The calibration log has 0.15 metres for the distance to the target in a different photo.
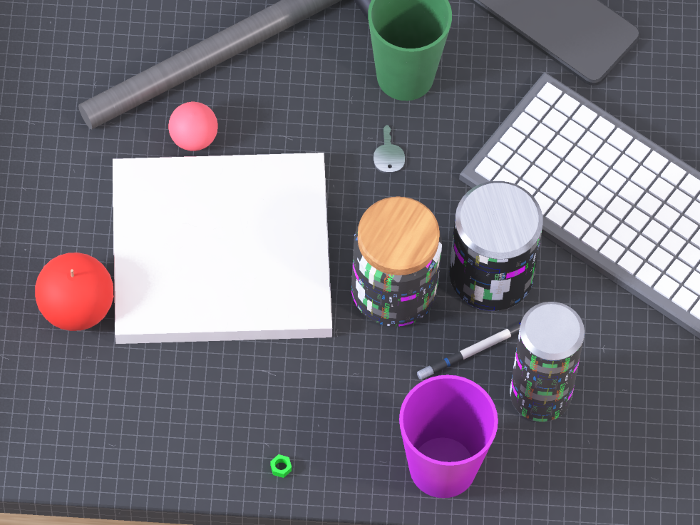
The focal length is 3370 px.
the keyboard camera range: 2.96 metres.
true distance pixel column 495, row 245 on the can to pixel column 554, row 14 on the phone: 0.31 metres.
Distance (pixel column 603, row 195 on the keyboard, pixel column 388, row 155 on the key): 0.19 metres.
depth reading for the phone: 3.05 metres.
